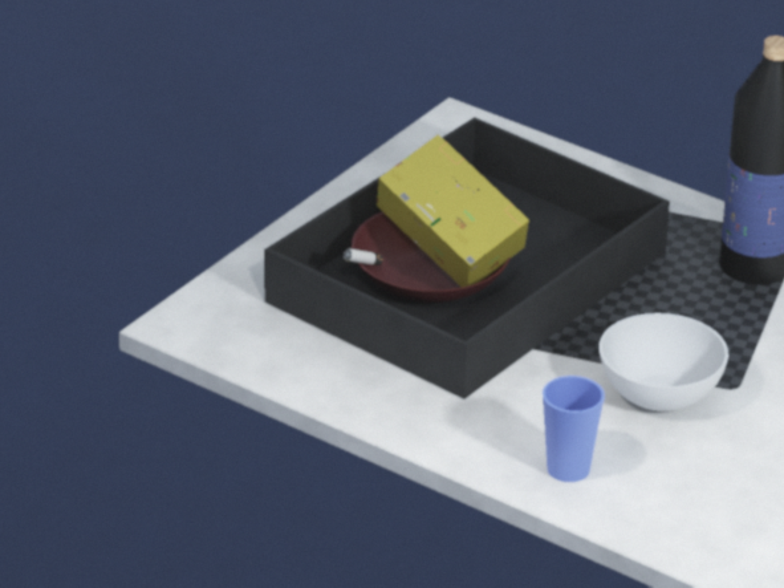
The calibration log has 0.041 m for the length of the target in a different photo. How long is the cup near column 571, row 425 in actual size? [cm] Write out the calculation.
Depth ≈ 339.2 cm
Endpoints: (573, 376), (573, 481)
Size in the image = 481 − 376 = 105 px
Focal length ≈ 3100 px
Real size = depth × size in the image ÷ focal length = 339.2 × 105 ÷ 3100 = 11.5 cm
